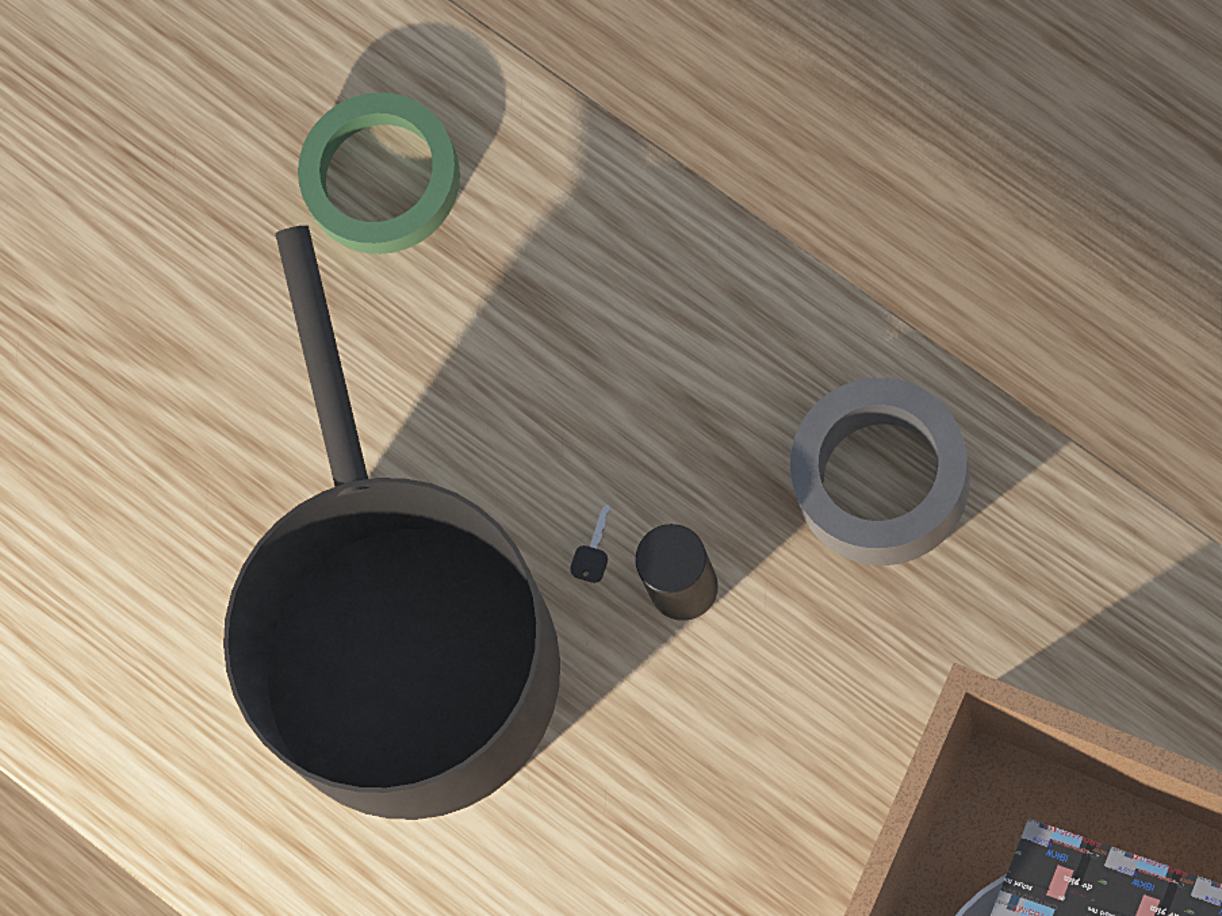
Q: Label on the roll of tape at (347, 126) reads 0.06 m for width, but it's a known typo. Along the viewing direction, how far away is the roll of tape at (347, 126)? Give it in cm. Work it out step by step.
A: Real size ≈ 10.3 cm
Endpoints: (309, 208), (448, 138)
Size in the image = sqrt((448 - 309)^2 + (208 - 138)^2) = 156 px
Focal length ≈ 4280 px
Depth = focal length * real size / size in the image = 4280 * 10.3 / 156 = 282.6 cm
